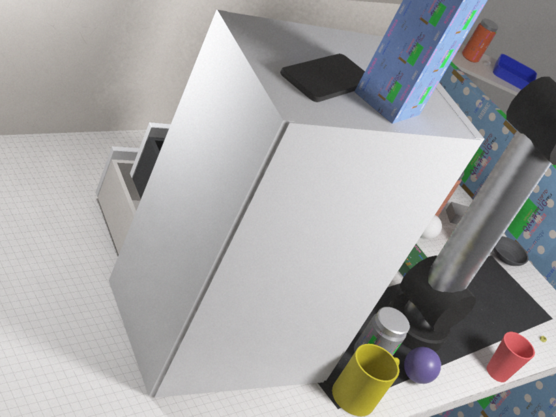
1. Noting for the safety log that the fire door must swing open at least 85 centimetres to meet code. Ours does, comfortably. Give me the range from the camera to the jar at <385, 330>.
The jar at <385, 330> sits about 161 centimetres away.
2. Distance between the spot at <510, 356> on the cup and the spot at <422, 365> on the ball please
Roughly 20.2 centimetres.
